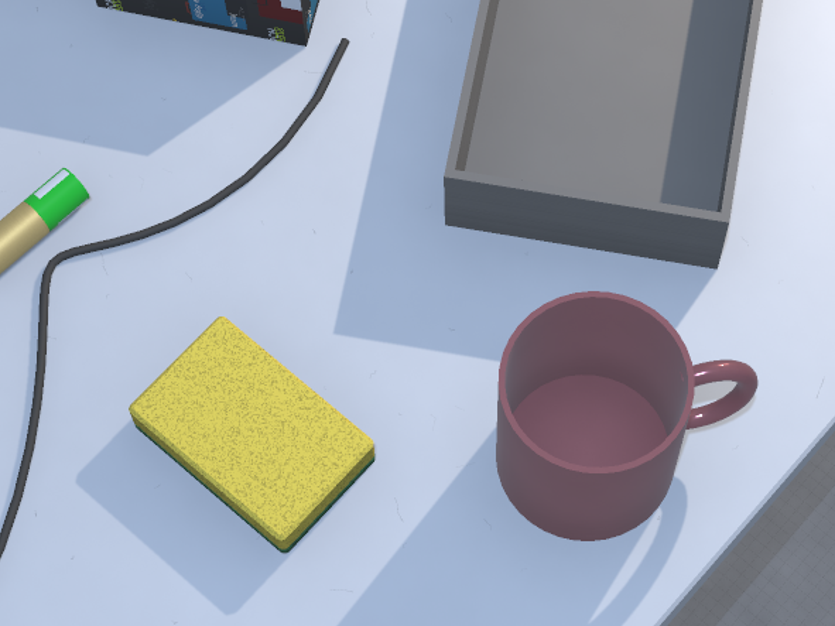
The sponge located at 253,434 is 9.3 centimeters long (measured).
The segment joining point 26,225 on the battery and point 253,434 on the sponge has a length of 14.5 centimeters.
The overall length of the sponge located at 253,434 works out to 9.3 centimeters.
